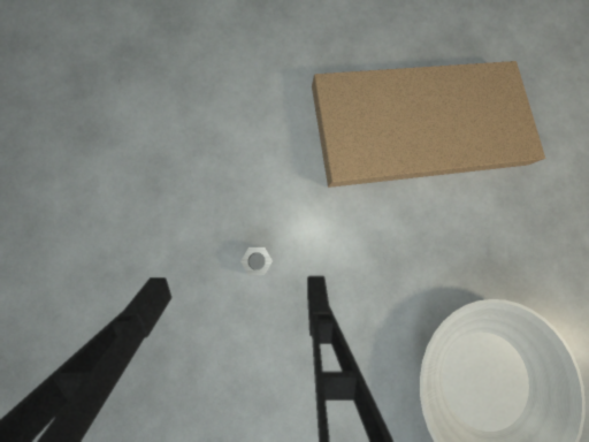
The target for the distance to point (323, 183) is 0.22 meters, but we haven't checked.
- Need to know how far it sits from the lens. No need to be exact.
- approximately 0.27 meters
